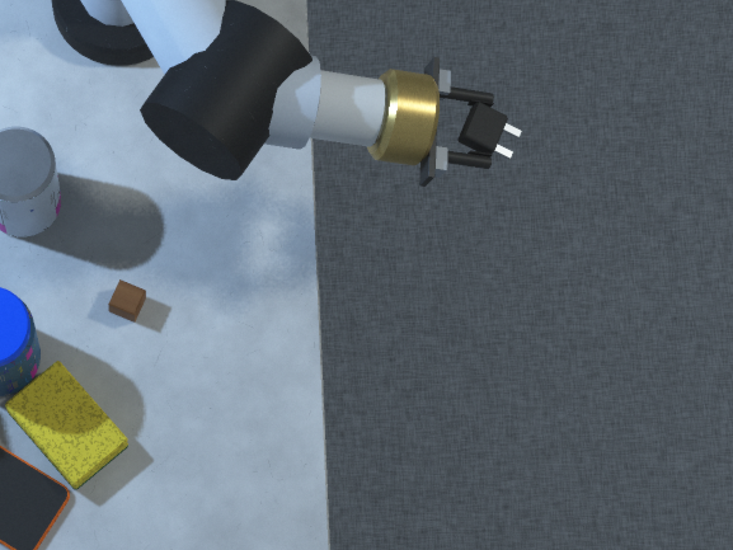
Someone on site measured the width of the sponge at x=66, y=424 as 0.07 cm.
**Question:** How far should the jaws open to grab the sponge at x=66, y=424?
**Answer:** Roughly 0.07 meters. The 0.07 cm figure must have the wrong number or unit.

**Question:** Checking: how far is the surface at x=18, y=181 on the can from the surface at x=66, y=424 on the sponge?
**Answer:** approximately 0.23 meters

